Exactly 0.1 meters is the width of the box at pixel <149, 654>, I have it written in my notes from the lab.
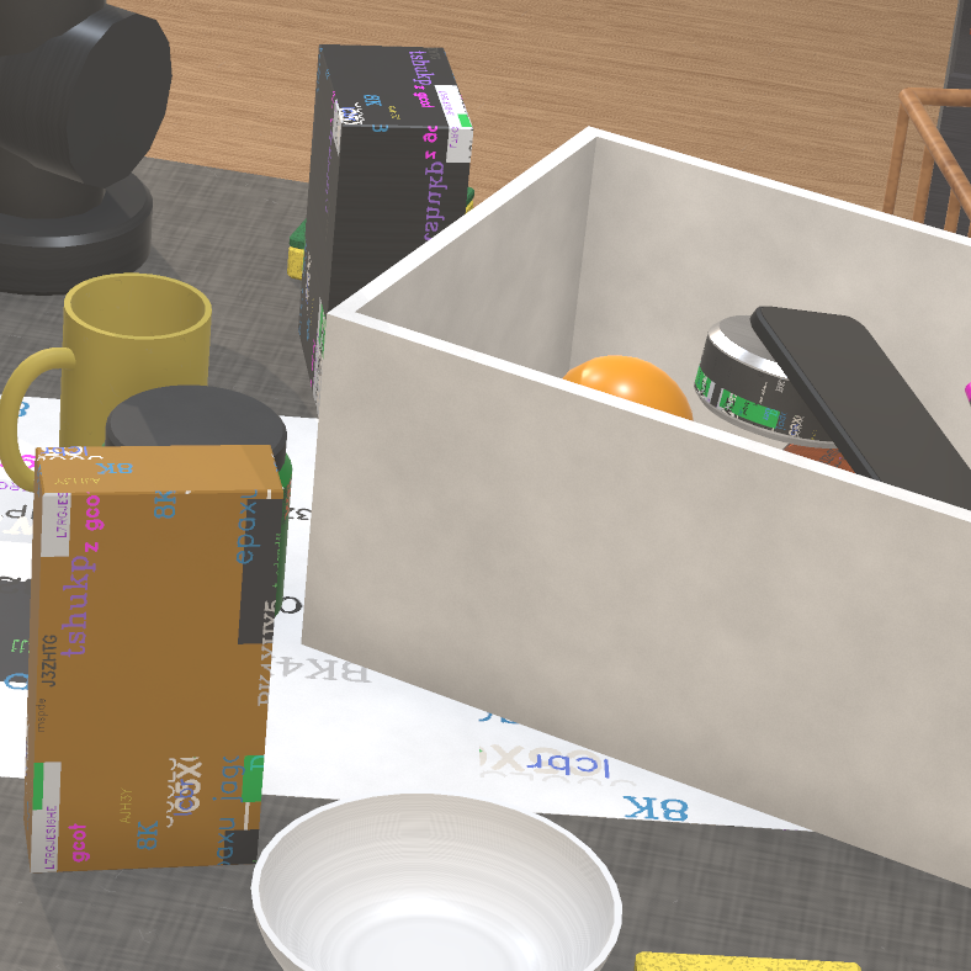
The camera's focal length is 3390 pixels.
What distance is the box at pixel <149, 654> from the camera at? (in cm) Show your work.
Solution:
True span = 10.0 cm (from the question)
Endpoints: (28, 655), (270, 662)
Span in the image = √((270 − 28)² + (662 − 655)²) = 242 px
Distance from the camera = focal length × true span ÷ span in the image = 3390 × 10.0 ÷ 242 = 140.1 cm
